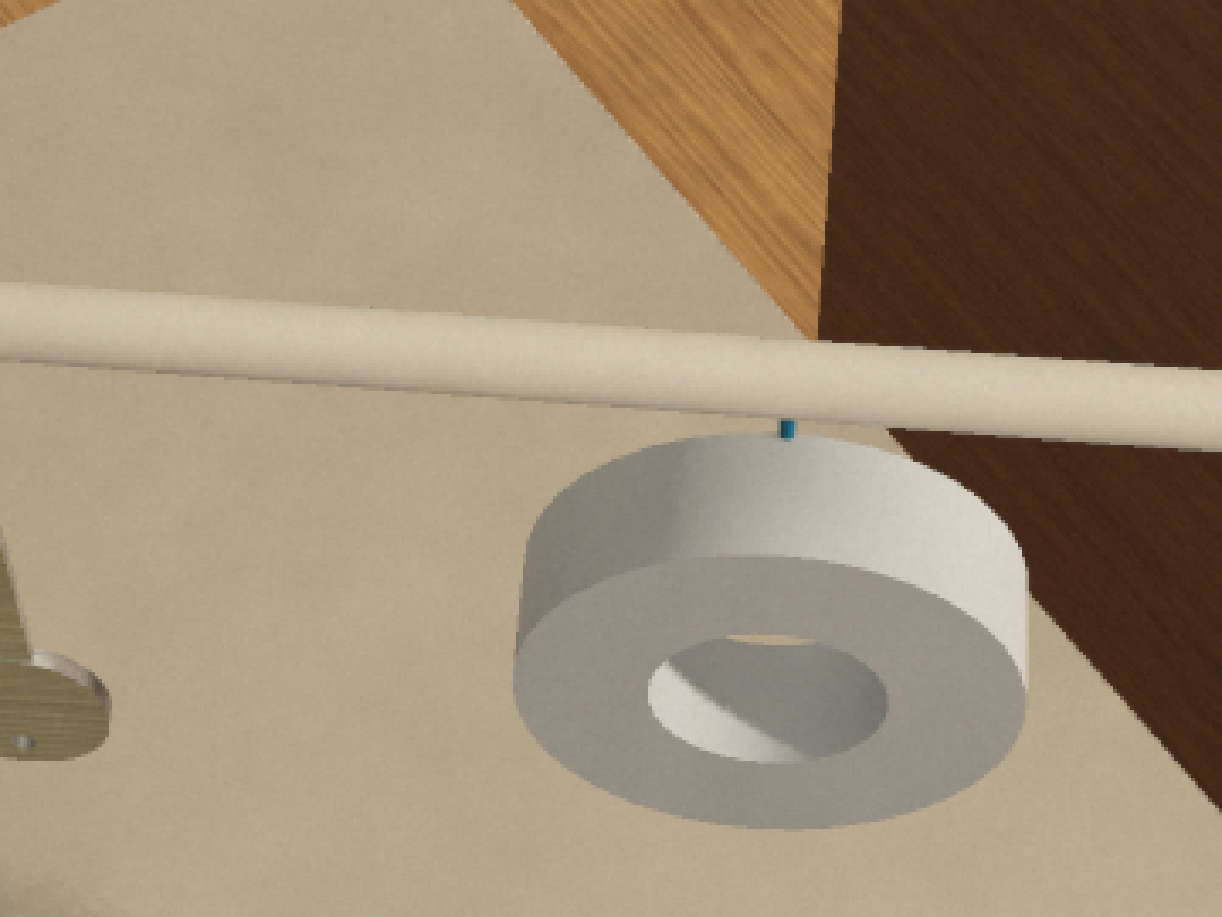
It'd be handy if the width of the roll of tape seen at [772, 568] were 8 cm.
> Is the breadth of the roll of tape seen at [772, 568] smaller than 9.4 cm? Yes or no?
Yes.
